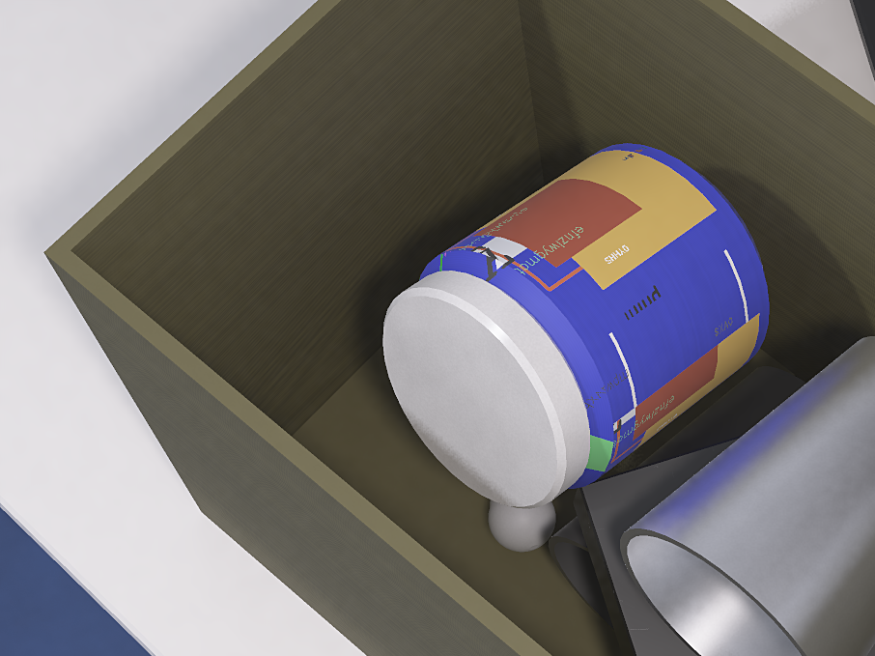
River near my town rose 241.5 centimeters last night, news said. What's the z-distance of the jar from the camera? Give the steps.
Actual size: about 8.6 cm
Endpoints: (505, 211), (651, 437)
Apparent size = sqrt((651 - 505)^2 + (437 - 211)^2) = 269 px
Focal length: about 2180 px
Depth = focal length * actual size / apparent size = 2180 * 8.6 / 269 = 69.7 cm
